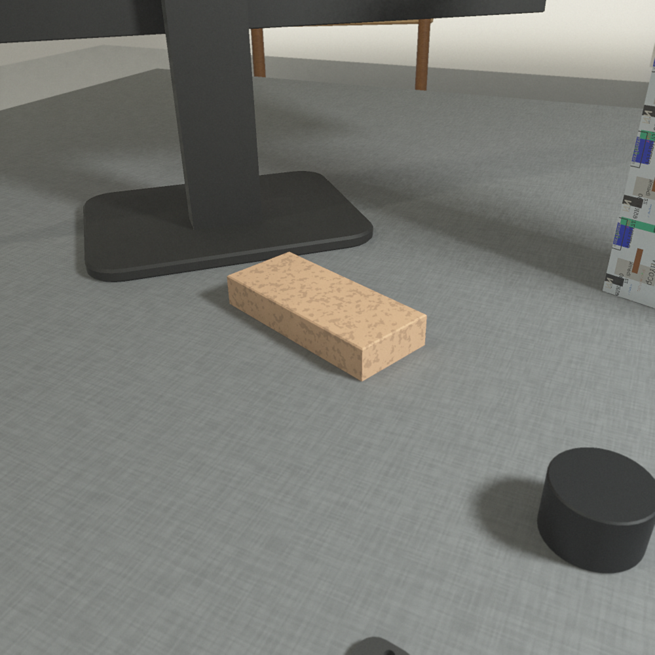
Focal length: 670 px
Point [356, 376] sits 36.2 centimetres from the camera.
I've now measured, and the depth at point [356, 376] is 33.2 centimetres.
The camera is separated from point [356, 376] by 33.2 centimetres.
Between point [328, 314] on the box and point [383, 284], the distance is 8.1 centimetres.
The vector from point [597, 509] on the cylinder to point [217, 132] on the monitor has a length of 33.9 centimetres.
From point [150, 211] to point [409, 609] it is 38 centimetres.
